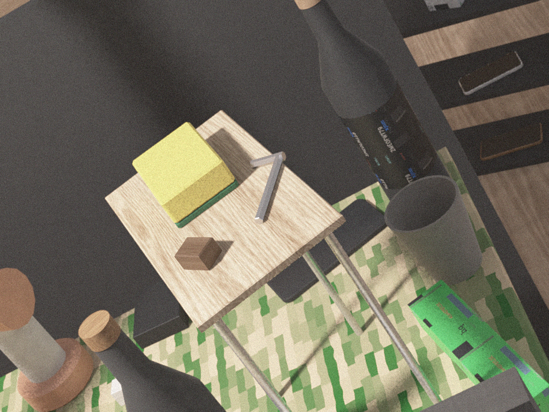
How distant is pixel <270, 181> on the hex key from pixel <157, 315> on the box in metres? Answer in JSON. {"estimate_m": 0.505}
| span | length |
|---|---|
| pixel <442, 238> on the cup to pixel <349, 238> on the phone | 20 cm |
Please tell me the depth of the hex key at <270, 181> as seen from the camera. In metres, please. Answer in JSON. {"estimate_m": 0.945}
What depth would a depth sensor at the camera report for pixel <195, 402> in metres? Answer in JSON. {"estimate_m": 0.97}
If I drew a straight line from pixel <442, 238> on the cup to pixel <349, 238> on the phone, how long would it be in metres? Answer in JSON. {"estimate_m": 0.2}
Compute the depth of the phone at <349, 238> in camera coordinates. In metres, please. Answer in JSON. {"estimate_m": 1.344}
